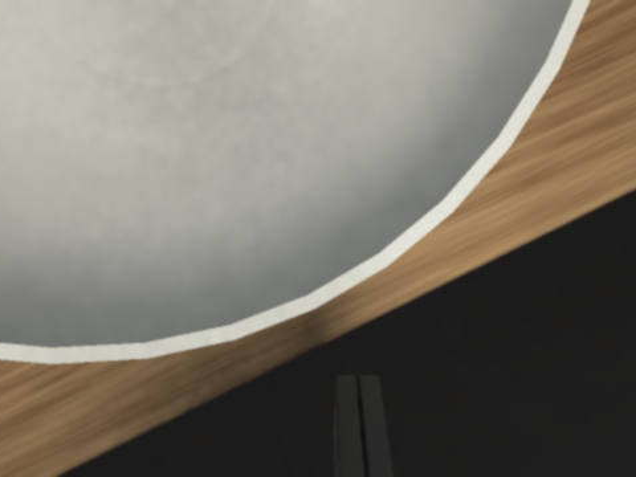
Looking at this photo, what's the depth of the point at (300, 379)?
That's 0.532 m.
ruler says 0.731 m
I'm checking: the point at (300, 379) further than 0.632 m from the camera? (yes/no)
yes
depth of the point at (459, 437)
Depth: 0.485 m.
